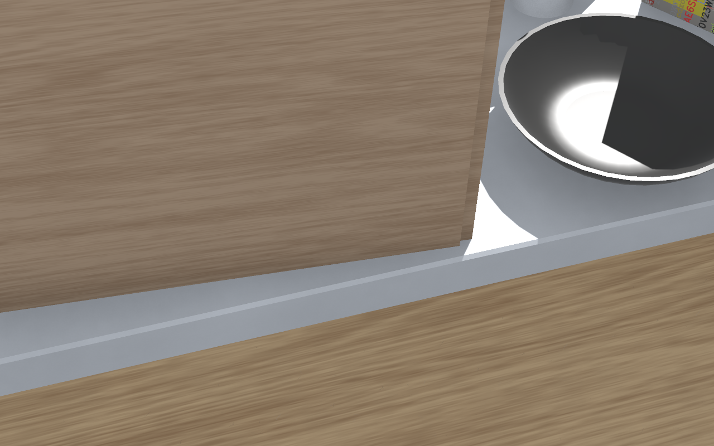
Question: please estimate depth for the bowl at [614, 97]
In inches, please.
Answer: about 26.3in

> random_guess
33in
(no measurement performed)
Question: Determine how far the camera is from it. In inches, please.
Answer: about 26.3in

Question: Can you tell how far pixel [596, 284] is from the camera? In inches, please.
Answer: about 58.9in

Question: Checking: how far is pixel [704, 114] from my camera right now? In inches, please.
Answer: about 25.6in

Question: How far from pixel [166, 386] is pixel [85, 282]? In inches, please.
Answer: about 33.3in

